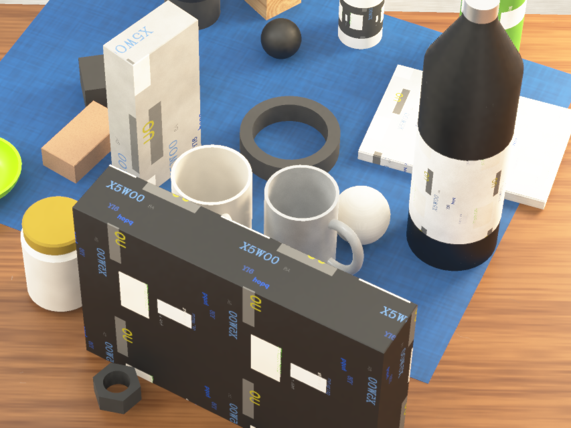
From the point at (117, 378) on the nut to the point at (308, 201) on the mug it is 0.25 m.
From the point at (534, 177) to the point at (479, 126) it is 0.23 m.
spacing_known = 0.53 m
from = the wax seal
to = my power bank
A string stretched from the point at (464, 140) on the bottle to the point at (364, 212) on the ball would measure 0.16 m.
